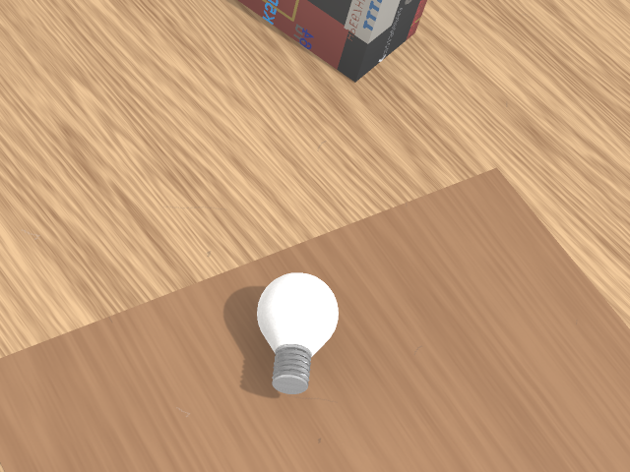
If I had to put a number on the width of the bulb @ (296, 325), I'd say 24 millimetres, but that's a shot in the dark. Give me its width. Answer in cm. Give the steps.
Depth ≈ 40.6 cm
Edge pixels: (257, 315), (322, 345)
Size in the image = sqrt((322 - 257)^2 + (345 - 315)^2) = 72 px
Focal length ≈ 1070 px
Real size = depth * size in the image / focal length = 40.6 * 72 / 1070 = 2.7 cm
